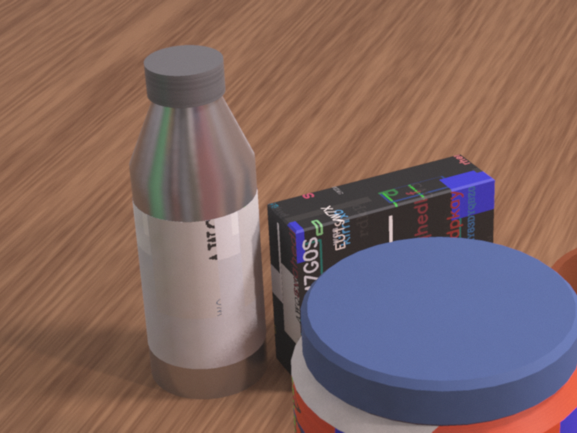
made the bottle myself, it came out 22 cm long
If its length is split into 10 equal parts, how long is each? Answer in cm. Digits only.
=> 2.2
